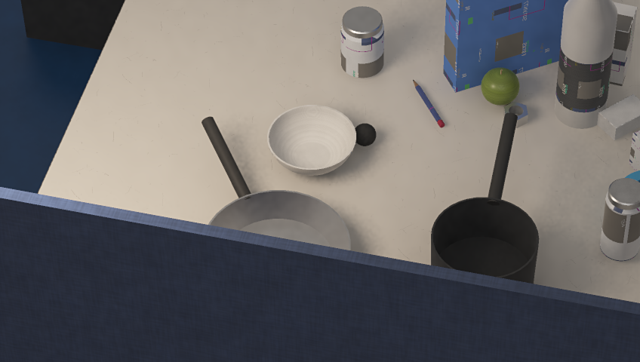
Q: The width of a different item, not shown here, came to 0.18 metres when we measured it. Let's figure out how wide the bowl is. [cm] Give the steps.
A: Distance ≈ 362.7 cm
Edge pixels: (267, 140), (355, 140)
Span in pixels = 355 − 267 = 88 px
Focal length ≈ 2160 px
Real span = distance × span in pixels / focal length = 362.7 × 88 / 2160 = 14.8 cm
